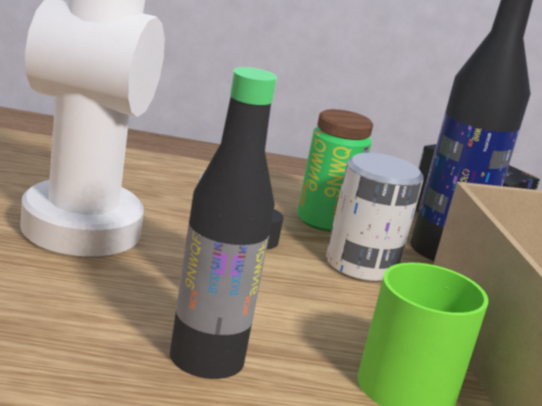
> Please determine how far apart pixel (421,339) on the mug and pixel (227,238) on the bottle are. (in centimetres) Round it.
16
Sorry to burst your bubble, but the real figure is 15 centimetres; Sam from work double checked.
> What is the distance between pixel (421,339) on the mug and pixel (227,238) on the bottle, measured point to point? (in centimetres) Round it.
15
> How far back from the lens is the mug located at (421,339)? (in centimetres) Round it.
61
